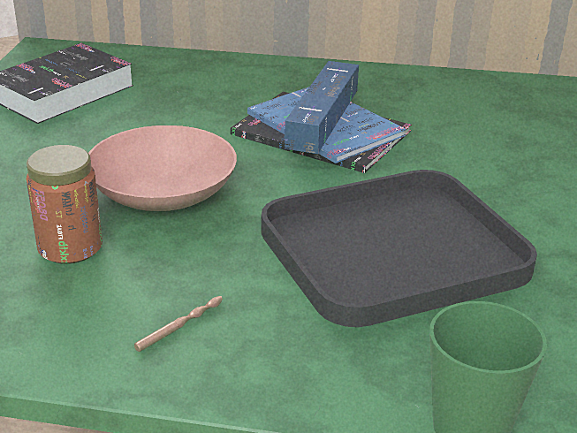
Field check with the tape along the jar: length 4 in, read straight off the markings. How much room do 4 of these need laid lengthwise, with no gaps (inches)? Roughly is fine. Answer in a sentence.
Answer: Going by the figure you gave, it's 16 in.
